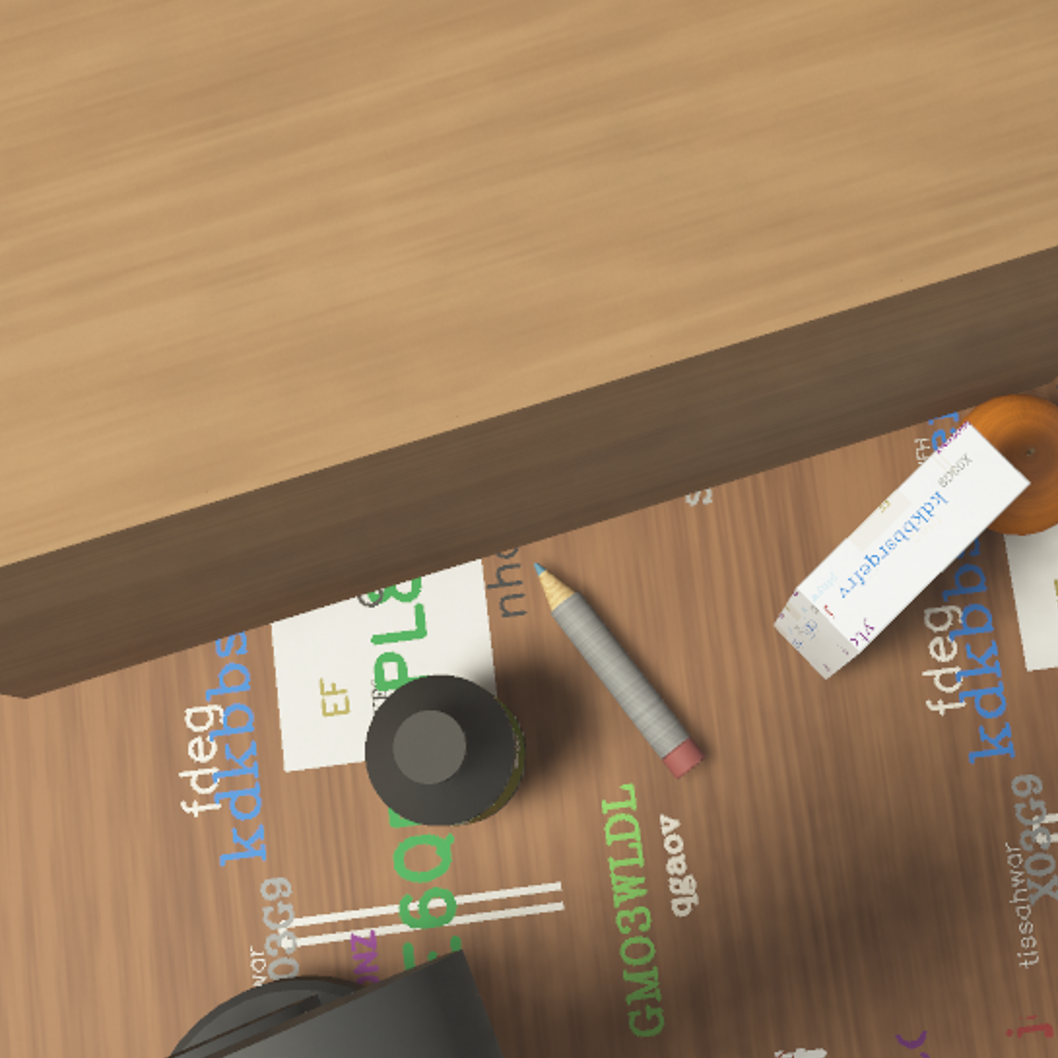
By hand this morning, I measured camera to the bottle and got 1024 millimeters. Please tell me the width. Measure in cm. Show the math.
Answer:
Distance = 102.4 cm (as stated)
Endpoints: (365, 751), (525, 751)
Size in the image = 525 - 365 = 160 px
Focal length ≈ 2150 px
Physical size = distance · size in the image / focal length = 102.4 · 160 / 2150 = 7.6 cm
